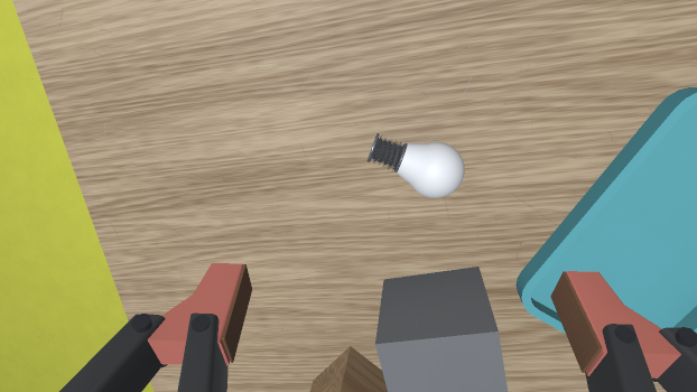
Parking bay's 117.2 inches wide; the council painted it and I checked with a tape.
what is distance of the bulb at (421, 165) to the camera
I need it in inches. The distance from the camera to the bulb at (421, 165) is 8.1 inches.
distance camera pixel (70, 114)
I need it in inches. Pixel (70, 114) has a depth from the camera of 10 inches.
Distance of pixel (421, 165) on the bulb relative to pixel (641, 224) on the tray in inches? Pixel (641, 224) on the tray and pixel (421, 165) on the bulb are 5 inches apart.
